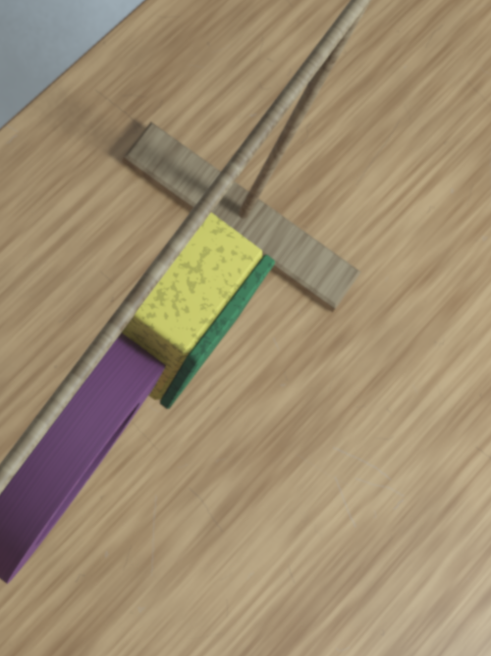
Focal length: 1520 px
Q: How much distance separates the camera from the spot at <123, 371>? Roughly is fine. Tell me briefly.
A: Somewhere near 25 inches.
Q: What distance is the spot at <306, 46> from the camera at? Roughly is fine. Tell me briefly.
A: Maybe 39 inches.
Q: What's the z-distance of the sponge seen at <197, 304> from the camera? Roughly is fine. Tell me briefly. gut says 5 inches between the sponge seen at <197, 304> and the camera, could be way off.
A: It's about 25 inches away.
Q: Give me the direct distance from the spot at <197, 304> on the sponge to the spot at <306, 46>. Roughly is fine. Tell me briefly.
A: Around 16 inches.
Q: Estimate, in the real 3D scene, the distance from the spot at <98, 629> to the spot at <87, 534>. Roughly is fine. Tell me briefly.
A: Somewhere around 2 inches.
